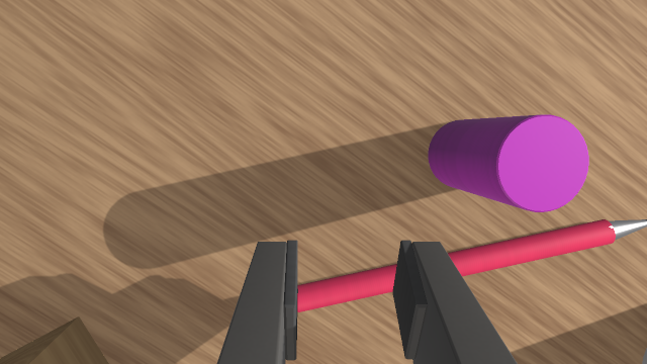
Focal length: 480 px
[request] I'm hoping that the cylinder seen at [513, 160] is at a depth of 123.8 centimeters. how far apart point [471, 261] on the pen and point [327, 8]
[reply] 8.1 centimeters.
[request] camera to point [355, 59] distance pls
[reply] 13.3 centimeters.
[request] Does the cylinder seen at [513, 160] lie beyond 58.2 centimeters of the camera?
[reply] No.
